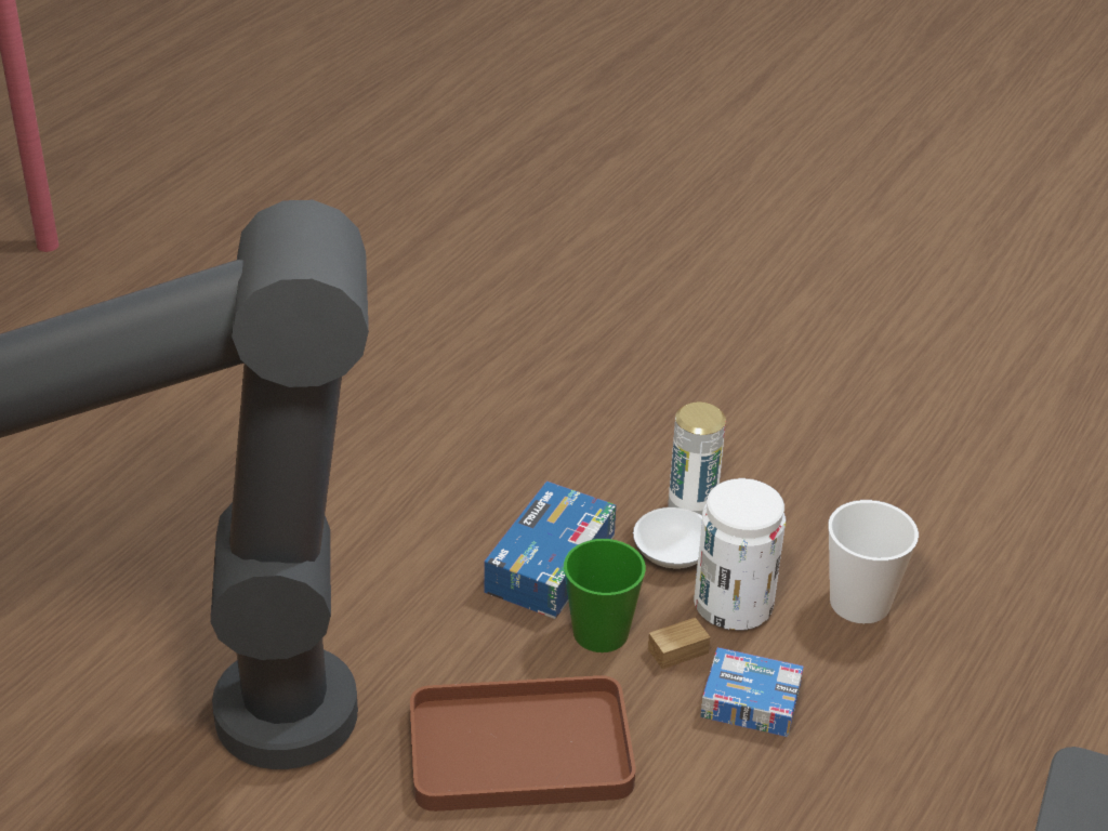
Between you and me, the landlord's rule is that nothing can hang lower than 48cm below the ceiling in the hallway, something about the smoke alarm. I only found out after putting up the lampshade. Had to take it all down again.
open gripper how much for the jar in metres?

about 0.08 m

